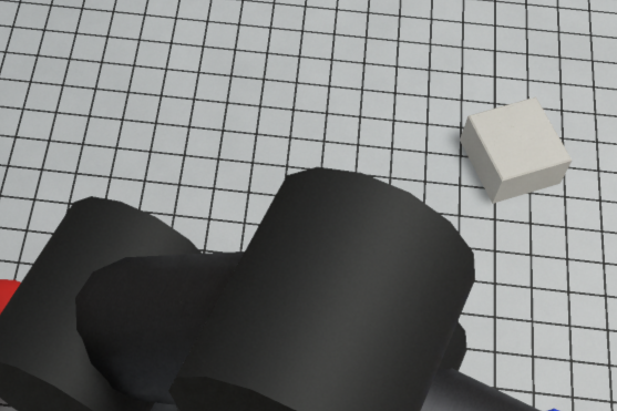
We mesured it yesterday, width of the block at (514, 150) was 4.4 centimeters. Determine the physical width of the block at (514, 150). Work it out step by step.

Physical size = 4.4 cm (as stated)
There's nothing to calculate: the width is 4.4 cm.
